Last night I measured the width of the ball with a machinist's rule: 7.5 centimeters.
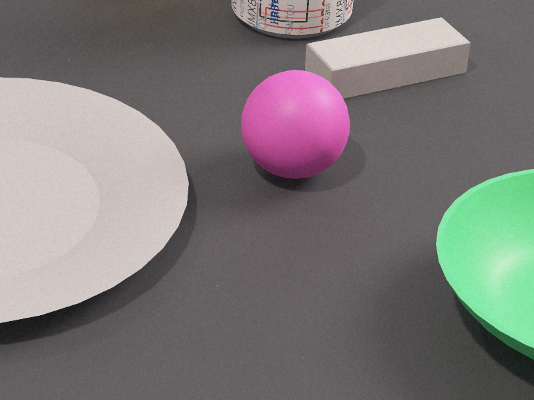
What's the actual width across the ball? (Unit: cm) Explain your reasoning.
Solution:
Actual size = 7.5 cm, as given
There's nothing to calculate: the width is 7.5 cm.
